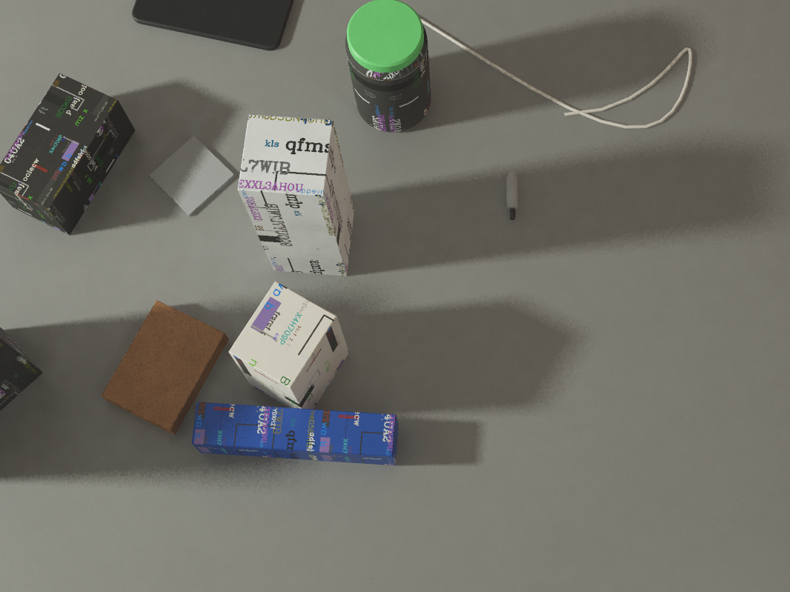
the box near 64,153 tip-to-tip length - 13.9 cm
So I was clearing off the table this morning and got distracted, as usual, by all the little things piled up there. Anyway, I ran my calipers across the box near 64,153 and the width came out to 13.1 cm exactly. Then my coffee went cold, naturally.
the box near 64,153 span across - 13.1 cm
